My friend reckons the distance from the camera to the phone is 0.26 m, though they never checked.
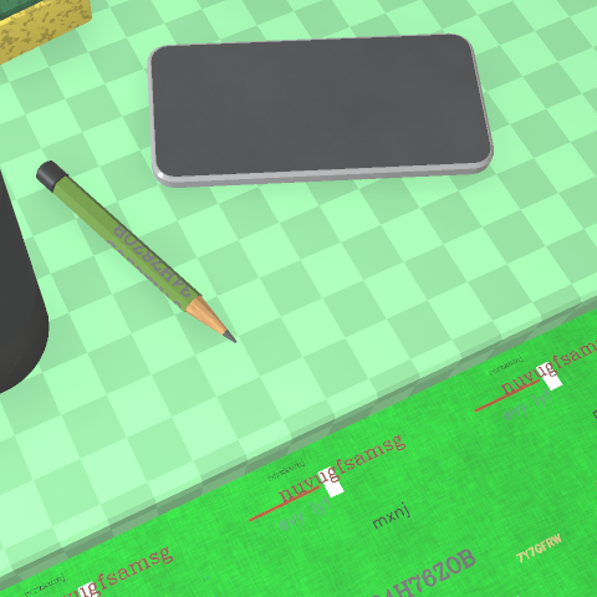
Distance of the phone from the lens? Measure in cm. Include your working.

Actual size ~ 15.3 cm
Edges: (149, 117), (484, 102)
Size in the image = sqrt((484 - 149)**2 + (117 - 102)**2) = 335 px
Focal length ~ 1000 px
Distance = focal length * actual size / size in the image = 1000 * 15.3 / 335 = 45.7 cm
